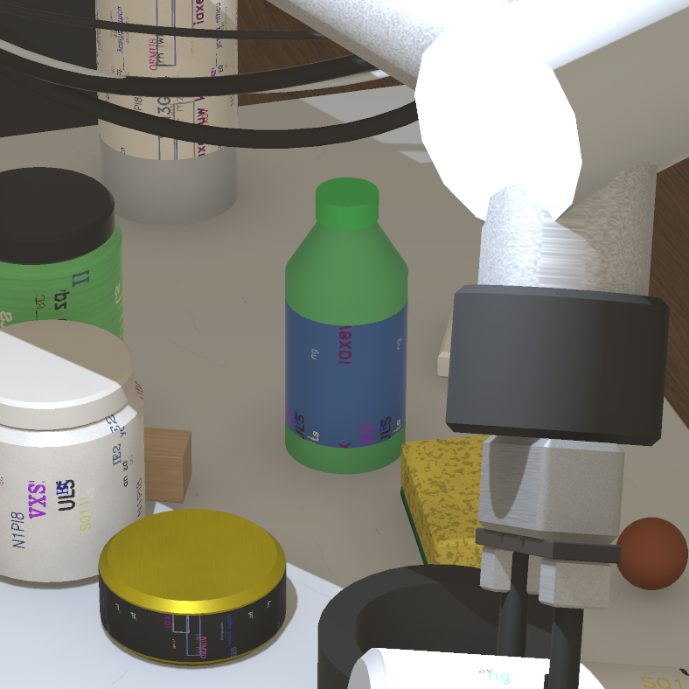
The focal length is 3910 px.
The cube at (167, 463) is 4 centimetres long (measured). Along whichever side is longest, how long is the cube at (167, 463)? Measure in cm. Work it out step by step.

True size ≈ 4.0 cm (as stated)
Answer: 4.0 cm
